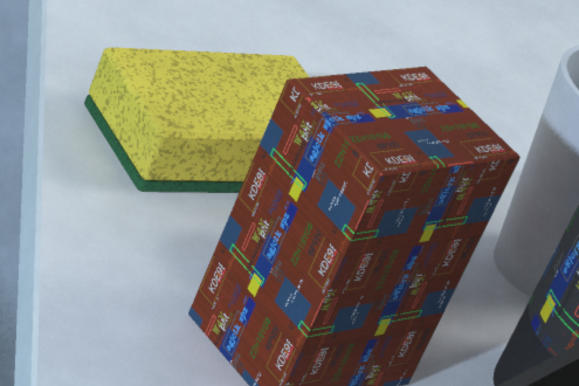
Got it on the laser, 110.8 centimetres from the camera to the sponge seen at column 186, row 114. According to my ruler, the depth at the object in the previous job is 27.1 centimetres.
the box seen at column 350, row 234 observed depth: 95.6 centimetres
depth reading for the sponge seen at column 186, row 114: 110.8 centimetres
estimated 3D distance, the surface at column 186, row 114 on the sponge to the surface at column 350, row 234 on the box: 17.6 centimetres
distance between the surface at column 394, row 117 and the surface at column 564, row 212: 16.8 centimetres
